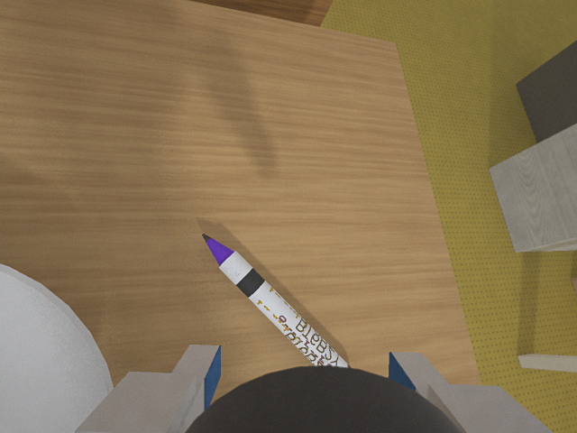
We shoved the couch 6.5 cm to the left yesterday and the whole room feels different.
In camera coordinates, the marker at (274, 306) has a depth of 21 cm.
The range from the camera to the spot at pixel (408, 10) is 168 cm.
